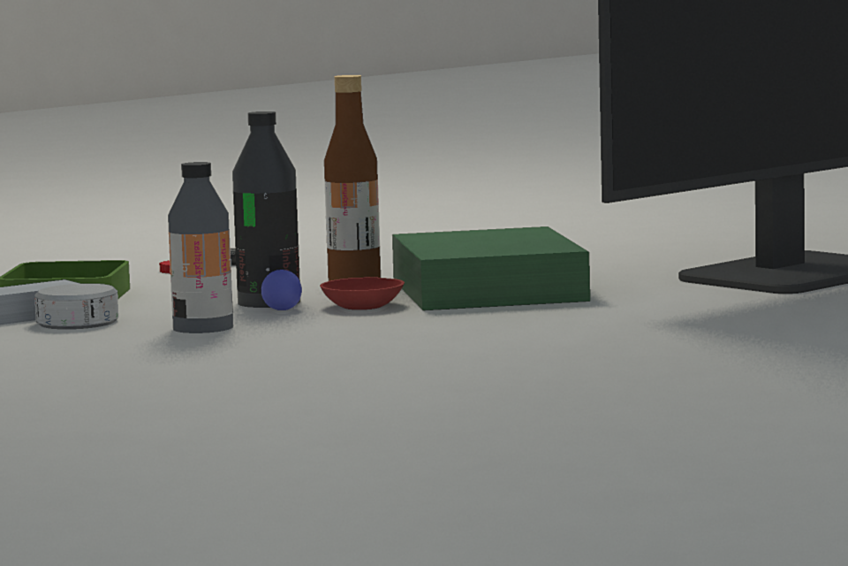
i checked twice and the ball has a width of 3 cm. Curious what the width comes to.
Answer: 3 cm.
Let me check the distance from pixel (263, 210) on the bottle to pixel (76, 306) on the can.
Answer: 17 cm.
